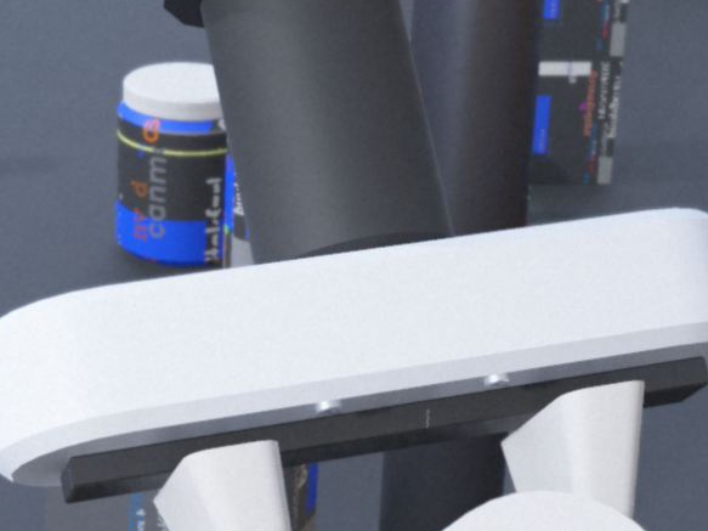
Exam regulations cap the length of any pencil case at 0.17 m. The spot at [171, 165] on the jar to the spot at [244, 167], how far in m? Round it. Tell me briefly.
About 1.03 m, straight-line.
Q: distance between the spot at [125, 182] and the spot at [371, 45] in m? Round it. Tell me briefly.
About 1.06 m, straight-line.
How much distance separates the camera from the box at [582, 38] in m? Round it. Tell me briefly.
1.66 m.
